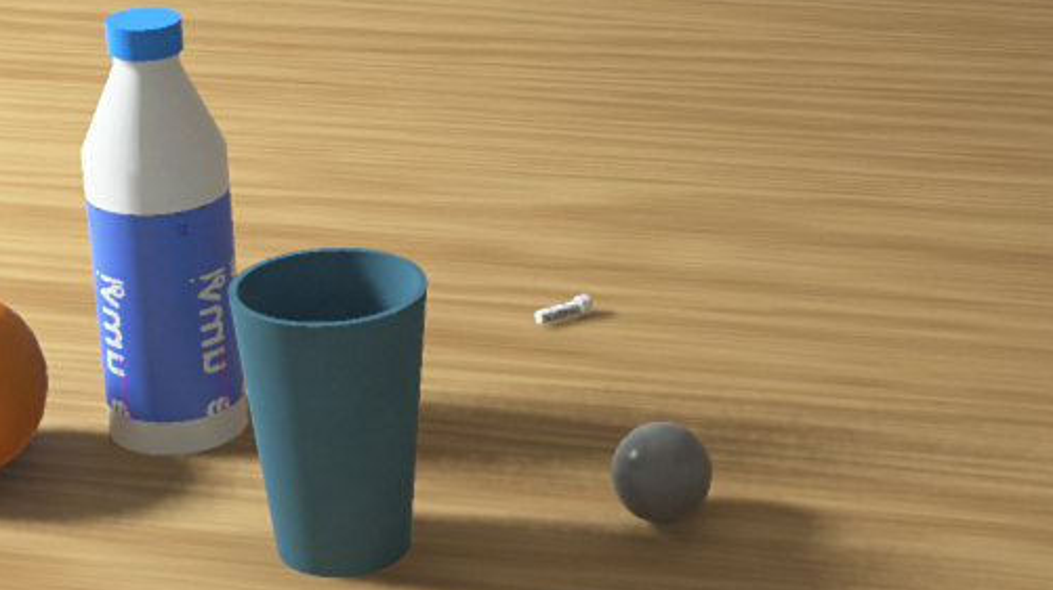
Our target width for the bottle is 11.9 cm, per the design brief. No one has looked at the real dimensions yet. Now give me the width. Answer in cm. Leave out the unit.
5.6
